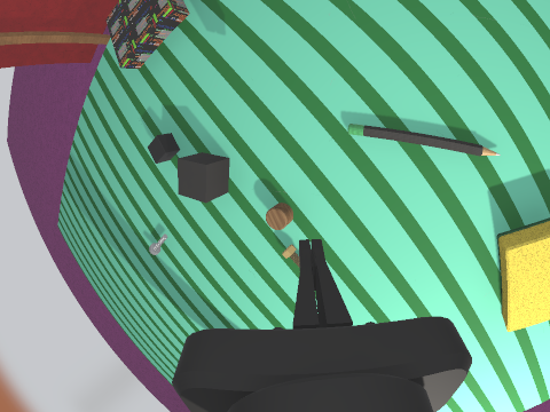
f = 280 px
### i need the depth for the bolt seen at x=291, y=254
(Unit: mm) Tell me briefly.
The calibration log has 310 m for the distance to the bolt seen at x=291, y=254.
About 312 millimeters, going by the photo. Is 310 m a typo?

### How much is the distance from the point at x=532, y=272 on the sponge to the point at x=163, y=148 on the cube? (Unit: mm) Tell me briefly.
Somewhere around 435 millimeters.

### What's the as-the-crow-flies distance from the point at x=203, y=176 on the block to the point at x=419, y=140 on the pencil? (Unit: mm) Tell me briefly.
It's about 220 millimeters.

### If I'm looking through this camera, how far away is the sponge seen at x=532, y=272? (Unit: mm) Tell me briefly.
The sponge seen at x=532, y=272 sits about 173 millimeters away.

